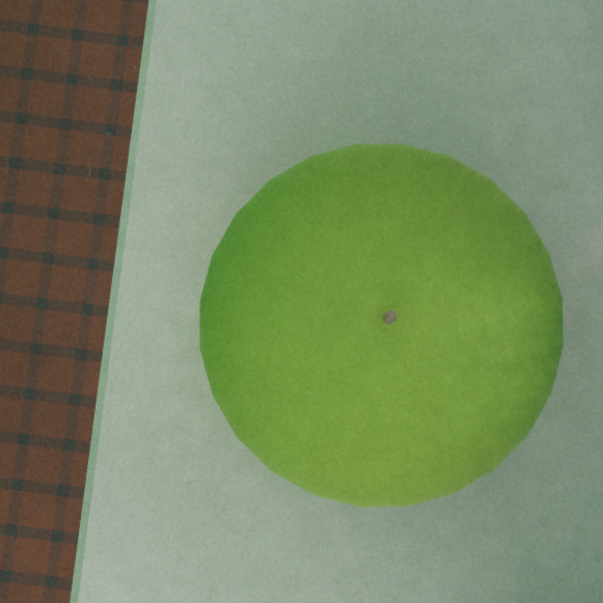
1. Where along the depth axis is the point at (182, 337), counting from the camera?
59.5 cm
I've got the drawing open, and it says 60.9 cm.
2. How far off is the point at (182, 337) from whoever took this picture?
60.9 cm
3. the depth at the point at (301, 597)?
60.6 cm
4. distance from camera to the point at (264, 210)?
55.3 cm
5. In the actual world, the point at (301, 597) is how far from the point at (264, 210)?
10.6 cm
